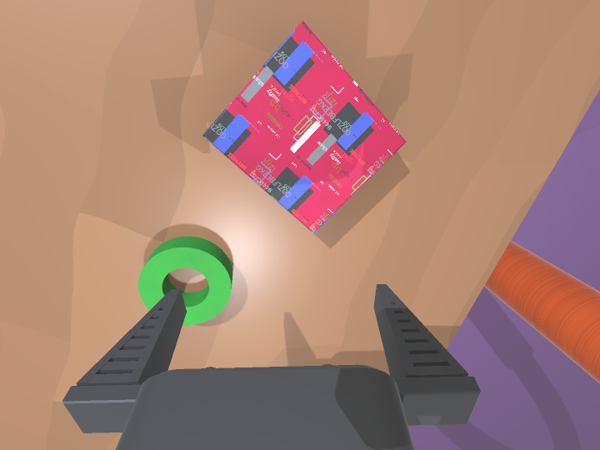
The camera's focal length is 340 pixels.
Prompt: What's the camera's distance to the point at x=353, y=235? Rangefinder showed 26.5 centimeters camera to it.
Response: 26.5 centimeters

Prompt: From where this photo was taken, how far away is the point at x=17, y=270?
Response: 24 centimeters

